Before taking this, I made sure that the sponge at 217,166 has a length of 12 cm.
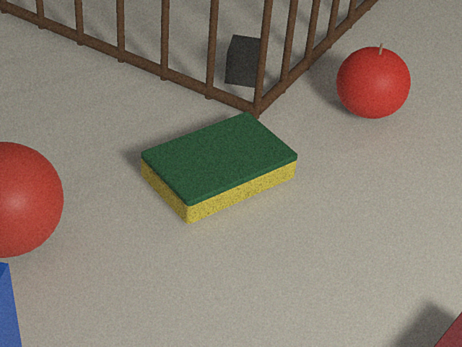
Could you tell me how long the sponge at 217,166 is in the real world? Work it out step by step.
Physical span = 12.0 cm, as given
So the length is 12.0 cm.
